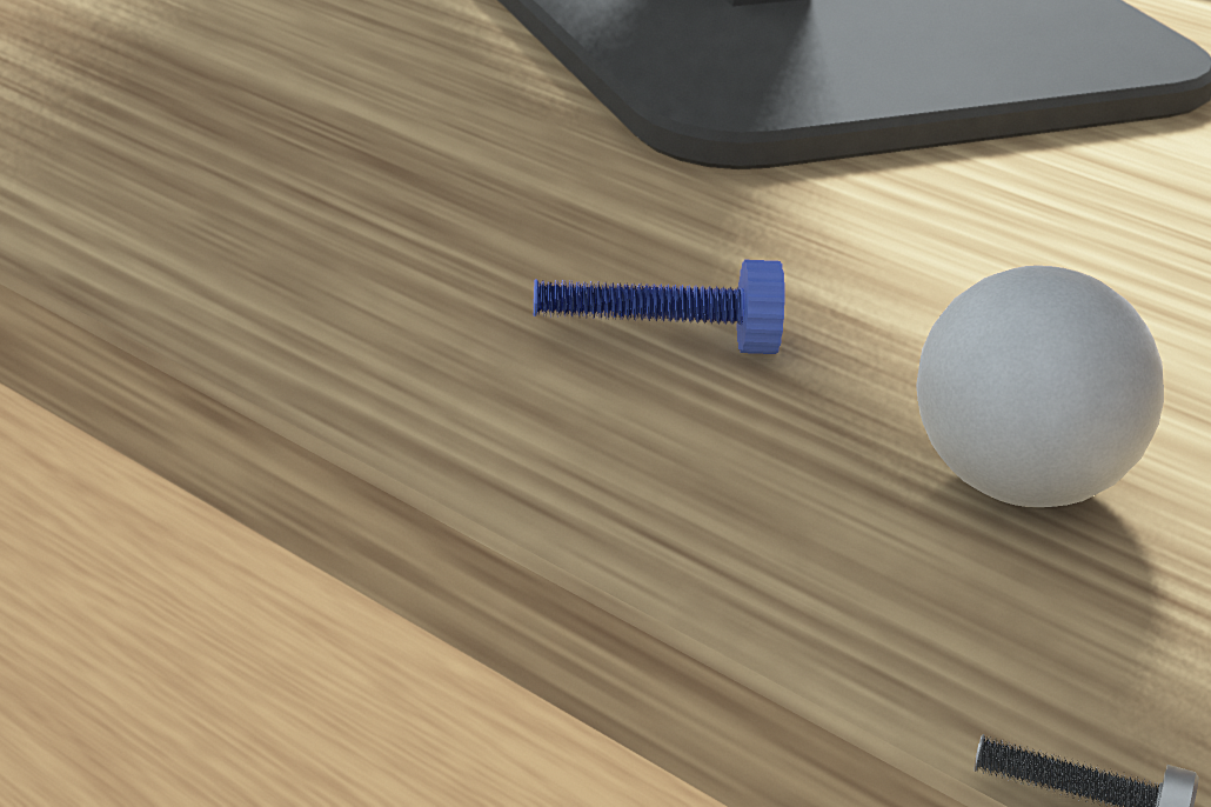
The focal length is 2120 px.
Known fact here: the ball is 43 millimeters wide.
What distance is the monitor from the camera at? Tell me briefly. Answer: 575 millimeters.
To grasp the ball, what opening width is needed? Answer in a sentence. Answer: The stated value is 43 millimeters.
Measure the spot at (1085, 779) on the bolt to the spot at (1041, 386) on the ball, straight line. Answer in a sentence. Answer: It comes to 76 millimeters.
